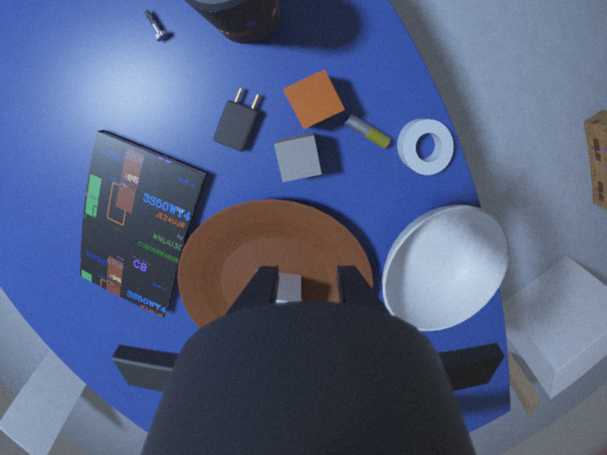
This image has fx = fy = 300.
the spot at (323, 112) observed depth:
25.3 centimetres
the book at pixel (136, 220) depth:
31.8 centimetres
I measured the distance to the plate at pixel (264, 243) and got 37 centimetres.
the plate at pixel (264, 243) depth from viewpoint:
37 centimetres
